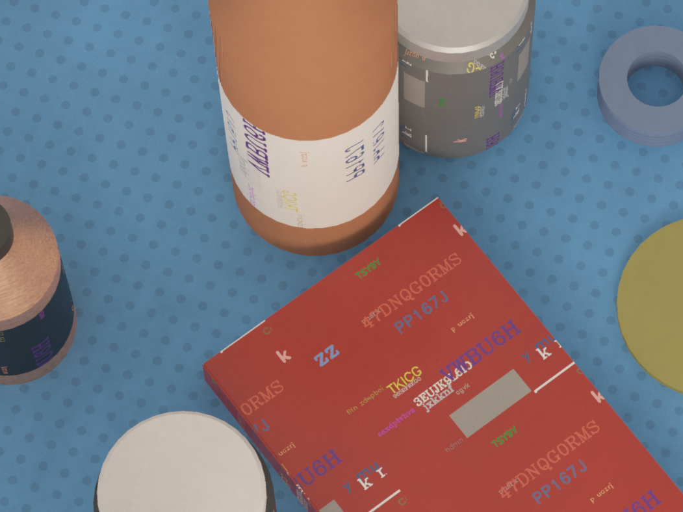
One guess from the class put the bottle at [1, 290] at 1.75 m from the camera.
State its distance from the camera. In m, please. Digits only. 1.59
